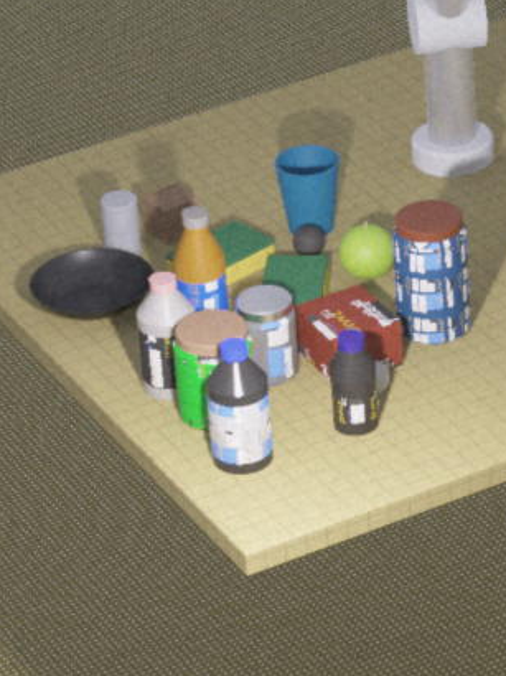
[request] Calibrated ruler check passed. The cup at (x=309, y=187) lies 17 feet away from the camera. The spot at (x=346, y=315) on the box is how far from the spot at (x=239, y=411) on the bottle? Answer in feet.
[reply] I get 1 foot.
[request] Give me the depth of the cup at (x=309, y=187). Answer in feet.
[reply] 17 feet from the camera.
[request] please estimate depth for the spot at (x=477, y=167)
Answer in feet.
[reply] That's 17.6 feet.
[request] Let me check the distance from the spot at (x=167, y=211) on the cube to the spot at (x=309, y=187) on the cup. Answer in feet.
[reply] It comes to 0.7 feet.
